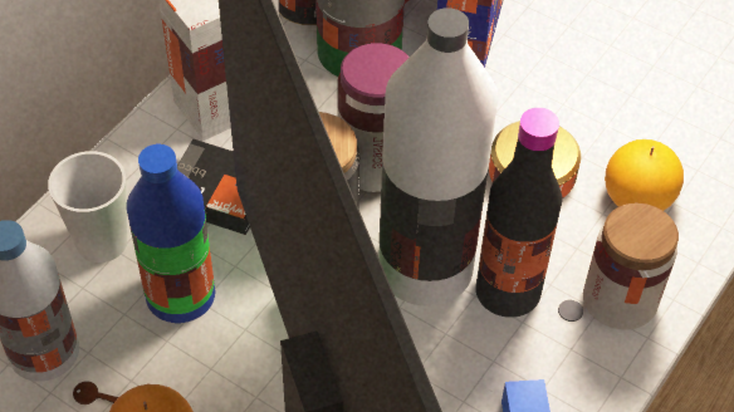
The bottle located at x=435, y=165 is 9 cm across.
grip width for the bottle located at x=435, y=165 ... 9 cm
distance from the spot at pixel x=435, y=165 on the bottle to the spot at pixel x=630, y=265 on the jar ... 21 cm
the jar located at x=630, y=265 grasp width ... 7 cm
